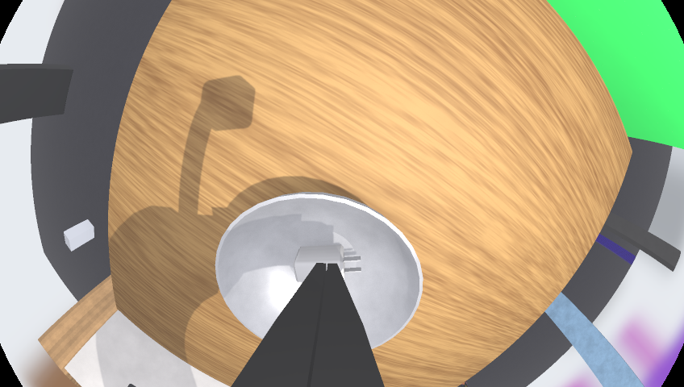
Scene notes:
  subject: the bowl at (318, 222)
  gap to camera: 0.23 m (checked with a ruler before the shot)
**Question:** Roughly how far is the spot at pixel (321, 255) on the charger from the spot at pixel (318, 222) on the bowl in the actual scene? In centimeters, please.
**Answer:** The Euclidean distance from the spot at pixel (321, 255) on the charger to the spot at pixel (318, 222) on the bowl measures 3.4 centimetres.

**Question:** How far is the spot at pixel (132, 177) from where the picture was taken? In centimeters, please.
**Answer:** In camera coordinates, the spot at pixel (132, 177) has a depth of 22.9 centimetres.

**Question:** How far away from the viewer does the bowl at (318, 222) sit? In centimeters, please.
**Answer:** The distance from the camera to the bowl at (318, 222) is 23 centimetres.

